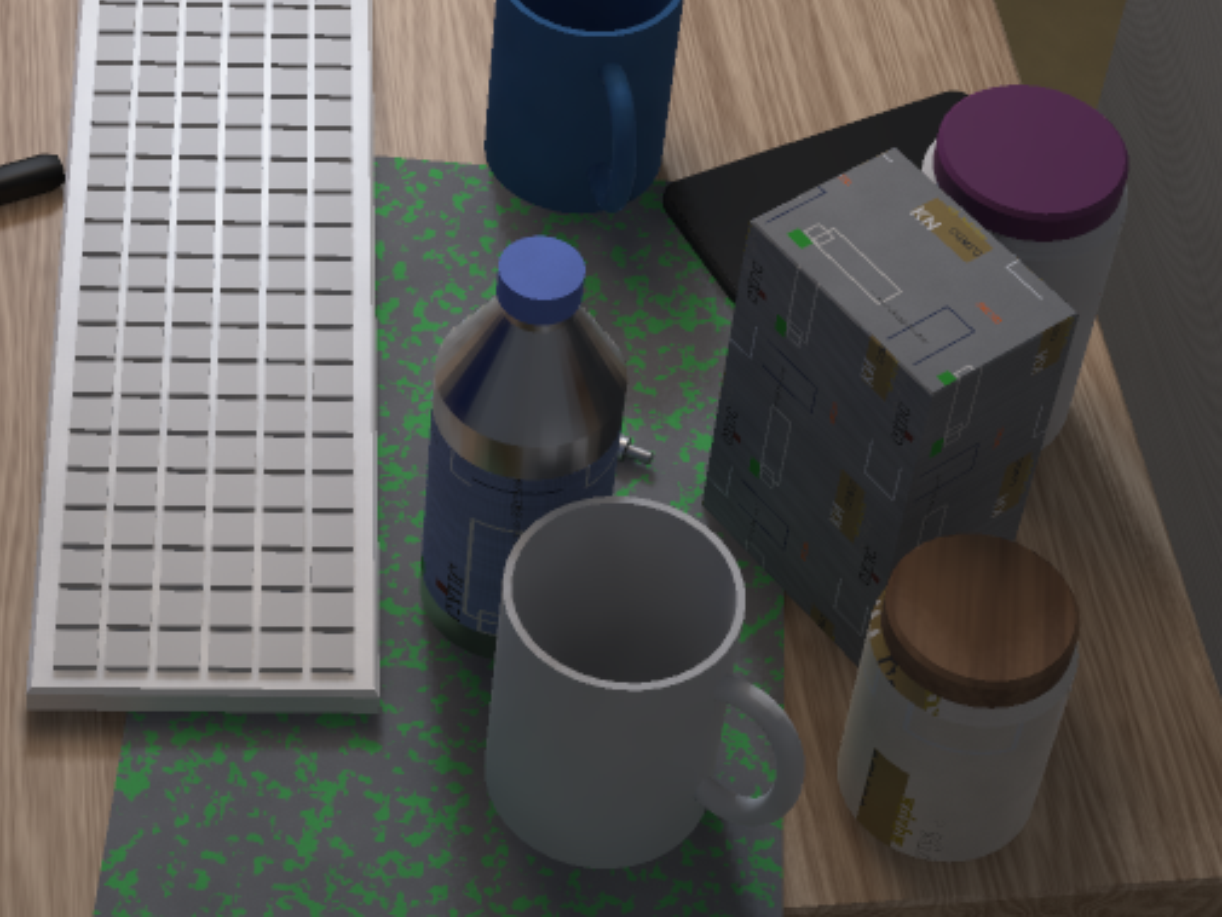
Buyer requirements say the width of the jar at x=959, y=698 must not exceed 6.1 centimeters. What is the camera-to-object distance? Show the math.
Actual size ≈ 7.1 cm
Edges: (860, 666), (1056, 728)
Apparent size = √((1056 - 860)² + (728 - 666)²) = 206 px
Focal length ≈ 3290 px
Distance = focal length · actual size / apparent size = 3290 · 7.1 / 206 = 113.4 cm
